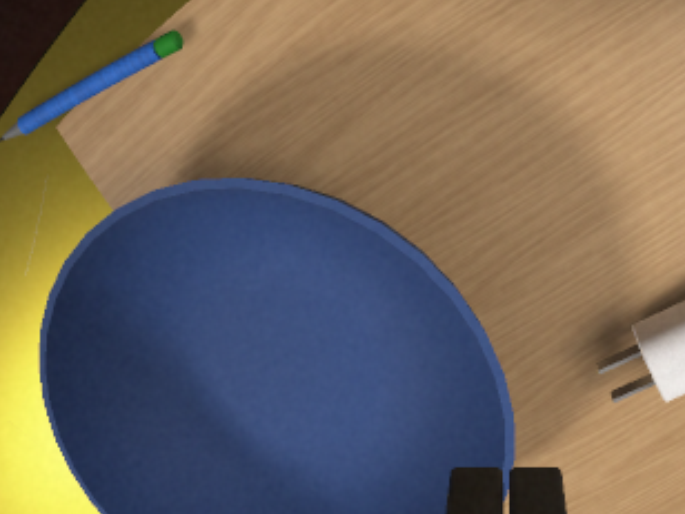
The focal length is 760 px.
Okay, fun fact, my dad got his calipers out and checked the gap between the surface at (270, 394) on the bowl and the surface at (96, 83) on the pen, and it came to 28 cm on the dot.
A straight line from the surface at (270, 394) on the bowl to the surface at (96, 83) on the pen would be 28 cm long.
